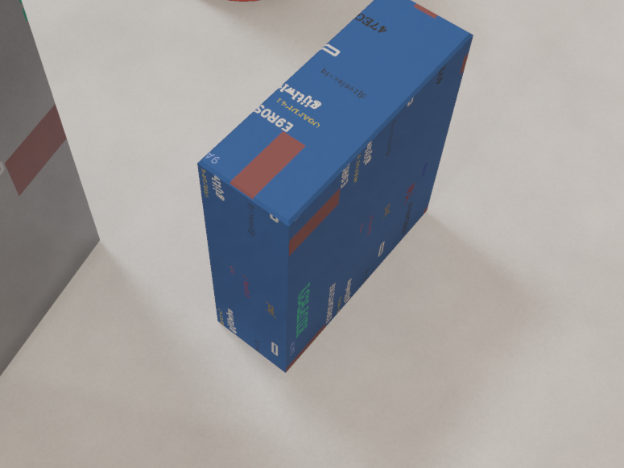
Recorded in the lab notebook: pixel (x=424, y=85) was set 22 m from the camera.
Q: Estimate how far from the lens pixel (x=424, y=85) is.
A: About 22 cm, going by the photo. Is 22 m a typo?
